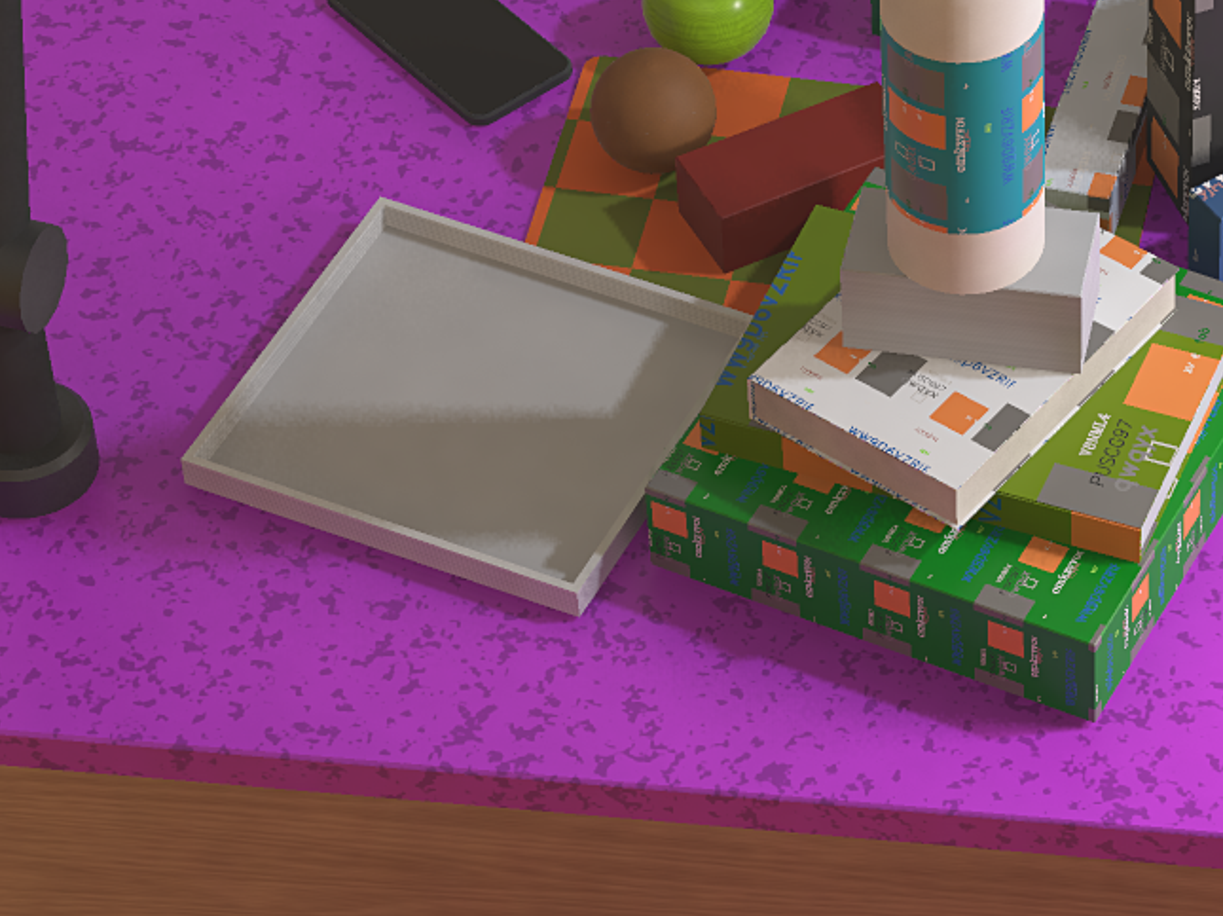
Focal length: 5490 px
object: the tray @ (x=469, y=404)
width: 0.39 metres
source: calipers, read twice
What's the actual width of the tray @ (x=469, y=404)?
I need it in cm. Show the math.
True size = 39.0 cm (your figure)
So the width is 39.0 cm.
